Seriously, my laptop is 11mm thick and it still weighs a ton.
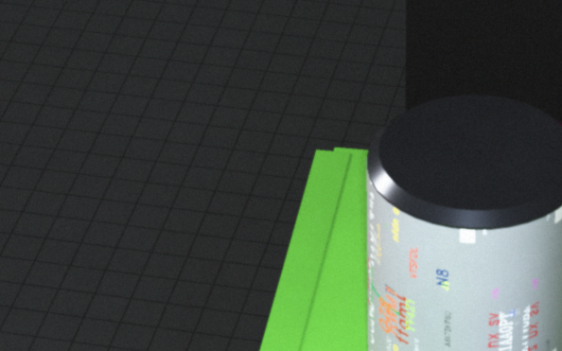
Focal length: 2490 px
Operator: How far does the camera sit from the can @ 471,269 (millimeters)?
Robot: 823mm
